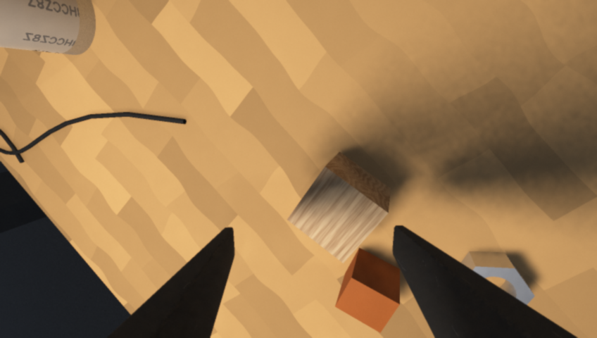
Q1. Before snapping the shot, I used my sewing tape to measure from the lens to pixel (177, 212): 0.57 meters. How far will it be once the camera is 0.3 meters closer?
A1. 0.27 meters

